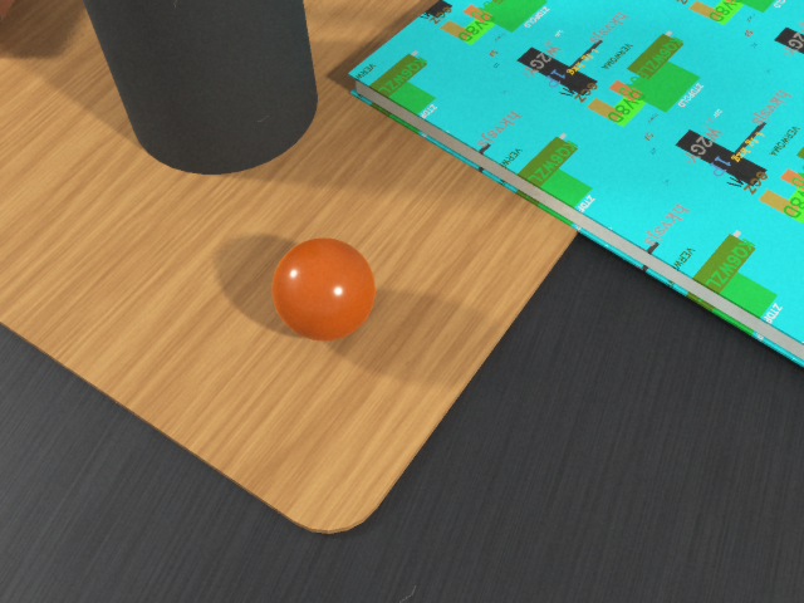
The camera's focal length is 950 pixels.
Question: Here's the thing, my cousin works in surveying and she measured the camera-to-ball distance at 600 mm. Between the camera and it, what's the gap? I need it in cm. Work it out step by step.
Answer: Depth = 60.0 cm, as given
Answer: 60.0 cm
